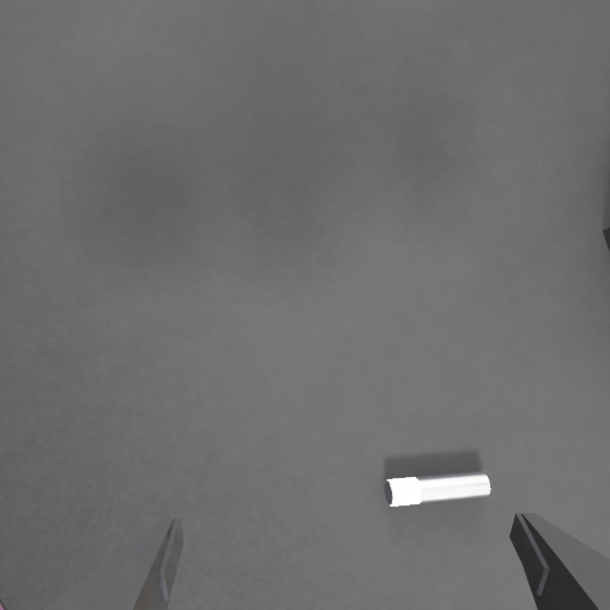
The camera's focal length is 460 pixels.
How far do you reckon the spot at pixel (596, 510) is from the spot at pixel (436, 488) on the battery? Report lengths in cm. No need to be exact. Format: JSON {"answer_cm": 9}
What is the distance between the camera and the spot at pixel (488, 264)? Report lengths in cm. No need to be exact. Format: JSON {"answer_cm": 22}
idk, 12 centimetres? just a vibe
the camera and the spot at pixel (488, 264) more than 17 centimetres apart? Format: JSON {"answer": true}
